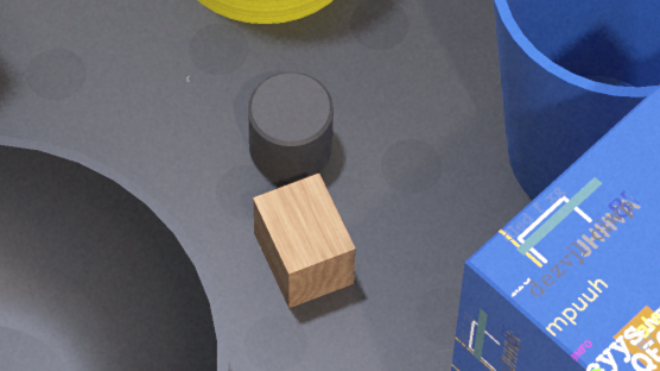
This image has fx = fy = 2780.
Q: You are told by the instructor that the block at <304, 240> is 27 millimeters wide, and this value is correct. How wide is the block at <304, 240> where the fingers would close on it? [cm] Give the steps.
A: Real span = 2.7 cm (from the question)
There's nothing to calculate: the width is 2.7 cm.
